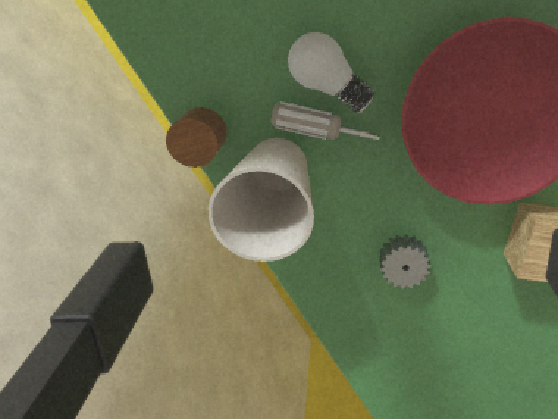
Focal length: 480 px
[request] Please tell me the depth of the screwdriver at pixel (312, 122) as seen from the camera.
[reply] 0.401 metres.
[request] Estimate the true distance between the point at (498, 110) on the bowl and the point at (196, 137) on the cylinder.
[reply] 0.264 metres.
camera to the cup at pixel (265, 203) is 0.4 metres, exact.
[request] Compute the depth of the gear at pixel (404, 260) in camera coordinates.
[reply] 0.416 metres.
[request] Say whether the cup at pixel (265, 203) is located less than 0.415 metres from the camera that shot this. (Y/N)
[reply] Y.
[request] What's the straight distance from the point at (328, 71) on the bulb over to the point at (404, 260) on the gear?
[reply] 0.184 metres.
